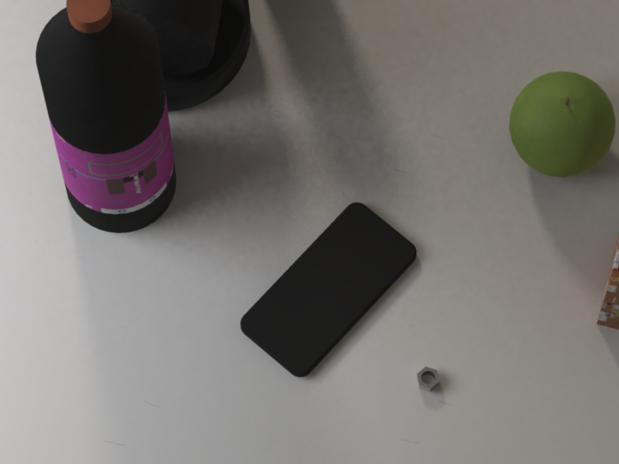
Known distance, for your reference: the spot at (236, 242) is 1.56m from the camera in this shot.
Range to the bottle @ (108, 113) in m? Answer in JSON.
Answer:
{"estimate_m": 1.4}
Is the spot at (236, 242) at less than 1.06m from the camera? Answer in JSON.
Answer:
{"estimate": false}
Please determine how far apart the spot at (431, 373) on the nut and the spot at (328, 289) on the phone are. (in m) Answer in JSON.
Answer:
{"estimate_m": 0.08}
